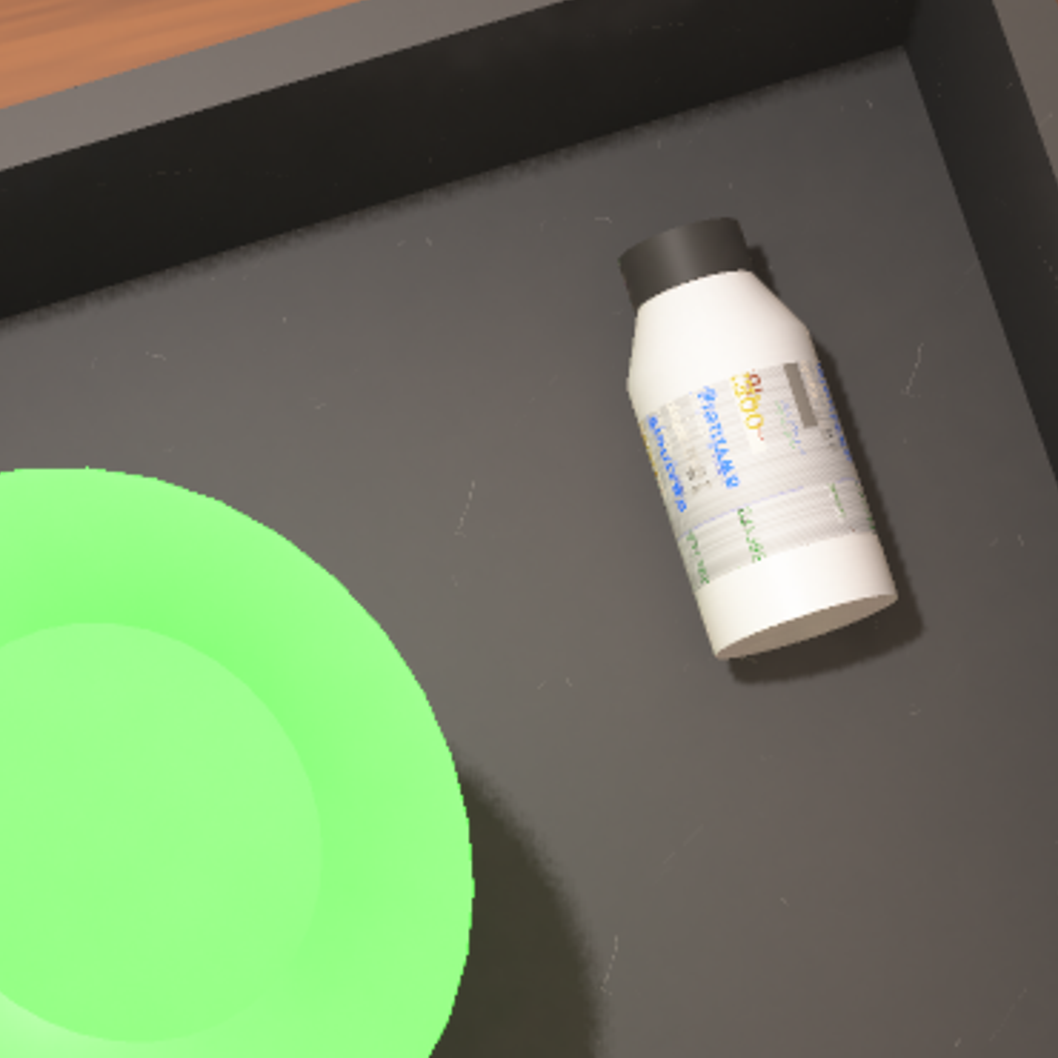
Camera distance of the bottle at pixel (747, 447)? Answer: about 0.894 meters
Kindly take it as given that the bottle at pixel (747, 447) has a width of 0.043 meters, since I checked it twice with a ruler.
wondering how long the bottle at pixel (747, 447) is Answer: about 0.1 meters
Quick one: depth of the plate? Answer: about 0.833 meters
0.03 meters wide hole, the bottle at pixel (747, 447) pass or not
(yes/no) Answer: no
